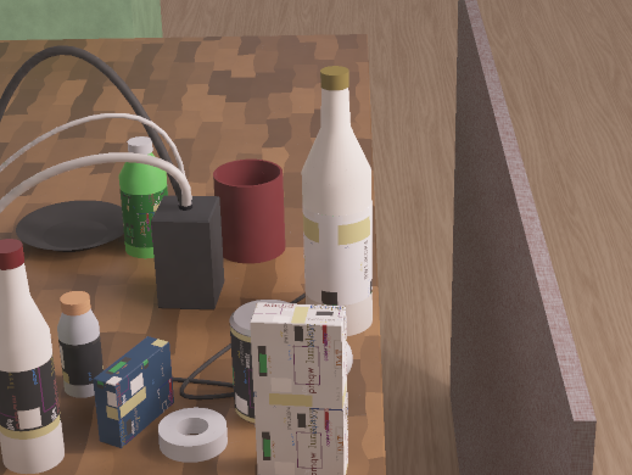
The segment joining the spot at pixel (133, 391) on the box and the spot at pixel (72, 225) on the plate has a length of 0.5 metres.
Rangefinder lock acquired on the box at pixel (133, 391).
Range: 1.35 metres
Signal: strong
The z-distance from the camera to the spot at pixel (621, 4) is 5.13 metres.
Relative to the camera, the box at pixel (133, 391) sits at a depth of 1.35 metres.
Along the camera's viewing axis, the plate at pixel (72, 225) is 1.79 metres out.
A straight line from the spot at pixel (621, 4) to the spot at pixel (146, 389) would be 4.09 metres long.
